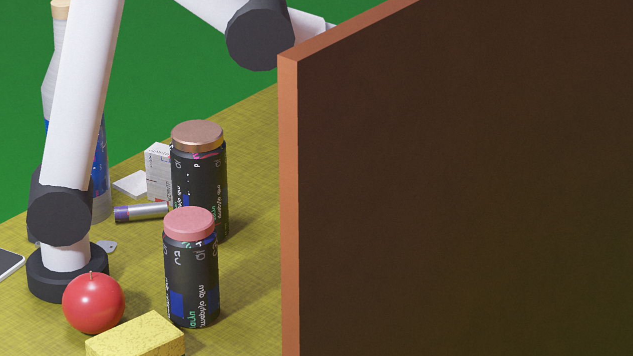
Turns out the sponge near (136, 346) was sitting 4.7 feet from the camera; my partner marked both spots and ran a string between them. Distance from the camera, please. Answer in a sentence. It's 4.7 feet away.
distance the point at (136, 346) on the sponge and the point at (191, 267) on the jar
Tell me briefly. Straight line: 0.3 feet.
